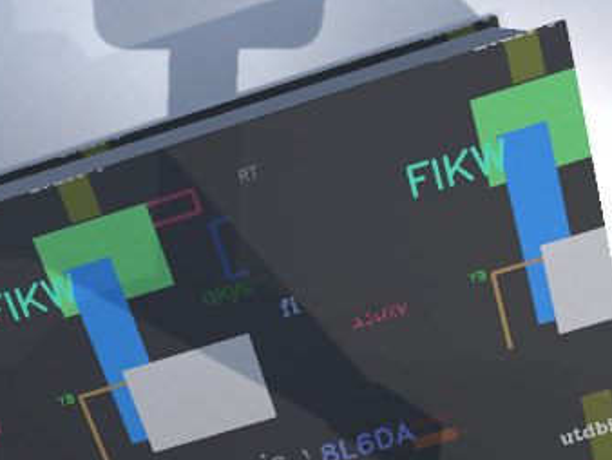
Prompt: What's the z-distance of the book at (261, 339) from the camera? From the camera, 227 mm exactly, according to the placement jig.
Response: 227 mm

